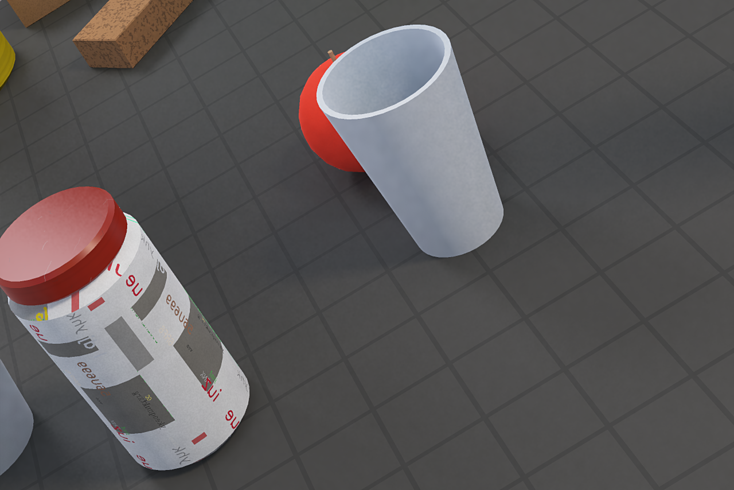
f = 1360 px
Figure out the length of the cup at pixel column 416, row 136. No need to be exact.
about 12 cm
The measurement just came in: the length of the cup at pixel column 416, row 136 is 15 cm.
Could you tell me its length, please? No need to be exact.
15 cm
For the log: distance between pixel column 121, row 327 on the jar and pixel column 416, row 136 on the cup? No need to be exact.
about 21 cm
